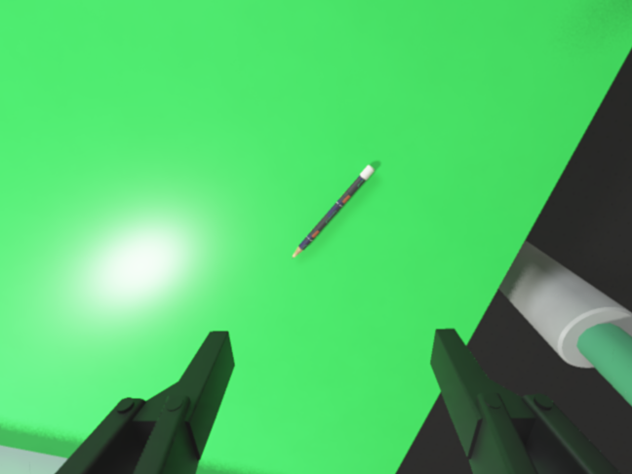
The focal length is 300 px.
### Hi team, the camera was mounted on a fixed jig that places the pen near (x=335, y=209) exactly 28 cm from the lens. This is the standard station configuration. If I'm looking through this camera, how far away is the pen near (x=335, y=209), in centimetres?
28 cm

